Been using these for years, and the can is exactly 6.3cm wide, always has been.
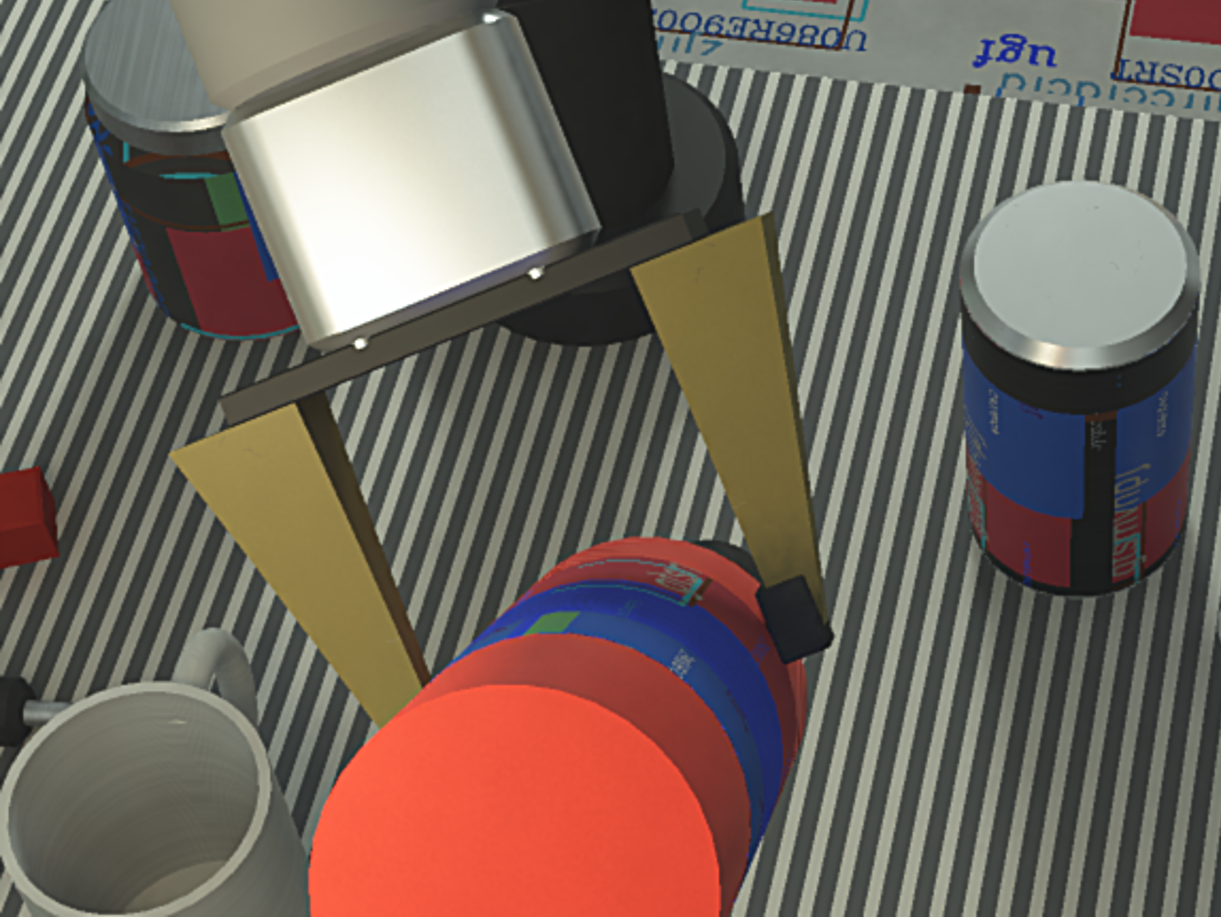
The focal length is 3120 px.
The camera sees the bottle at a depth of 44.6cm.
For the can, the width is 6.3cm.
